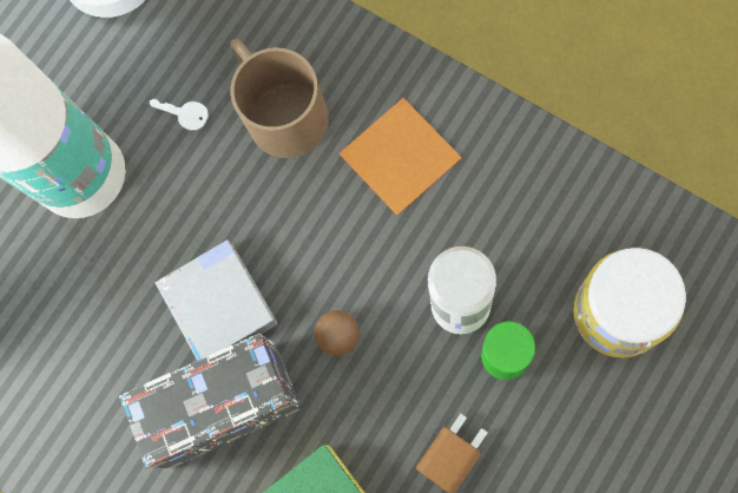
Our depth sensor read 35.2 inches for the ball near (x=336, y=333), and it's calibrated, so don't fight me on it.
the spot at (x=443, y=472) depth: 34.8 inches.
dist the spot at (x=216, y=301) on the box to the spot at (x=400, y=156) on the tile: 8.5 inches.
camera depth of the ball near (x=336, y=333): 35.2 inches.
